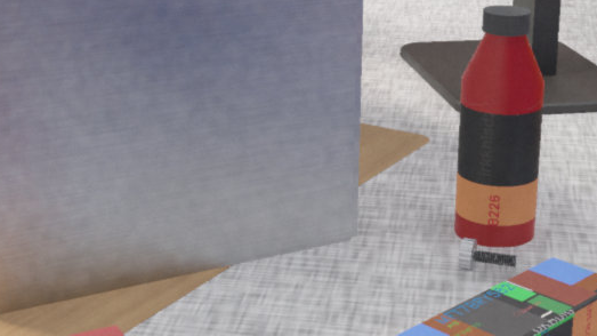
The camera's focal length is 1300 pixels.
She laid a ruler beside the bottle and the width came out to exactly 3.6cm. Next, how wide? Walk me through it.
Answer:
Real span ≈ 3.6 cm (from the question)
There's nothing to calculate: the width is 3.6 cm.
